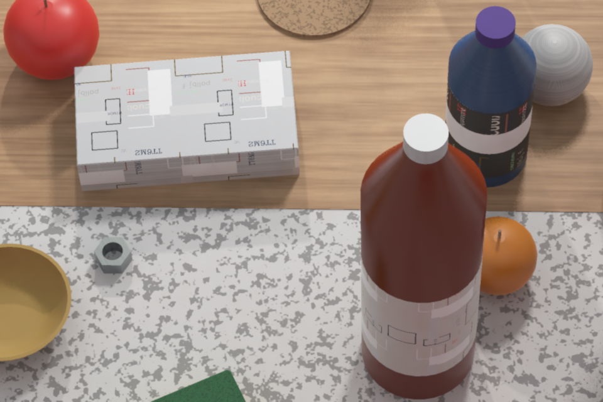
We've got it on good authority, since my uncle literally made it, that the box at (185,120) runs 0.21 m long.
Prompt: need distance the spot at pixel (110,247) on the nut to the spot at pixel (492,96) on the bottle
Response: About 0.39 m

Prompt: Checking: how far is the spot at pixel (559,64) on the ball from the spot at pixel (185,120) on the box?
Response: About 0.36 m

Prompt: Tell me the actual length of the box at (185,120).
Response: 0.21 m

